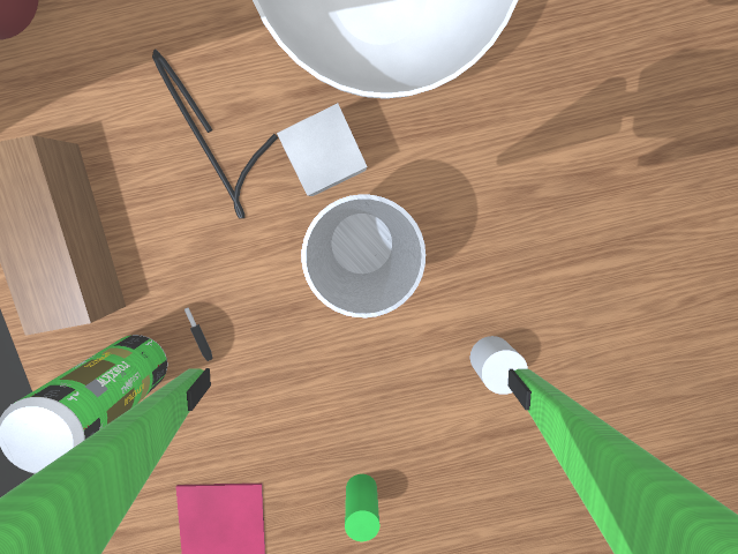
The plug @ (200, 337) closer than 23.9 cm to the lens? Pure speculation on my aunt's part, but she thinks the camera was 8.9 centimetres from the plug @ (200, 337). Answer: no
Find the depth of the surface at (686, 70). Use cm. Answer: 37.4 cm
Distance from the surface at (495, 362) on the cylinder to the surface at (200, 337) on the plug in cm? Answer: 26 cm
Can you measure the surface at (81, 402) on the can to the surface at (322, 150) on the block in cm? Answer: 23.6 cm
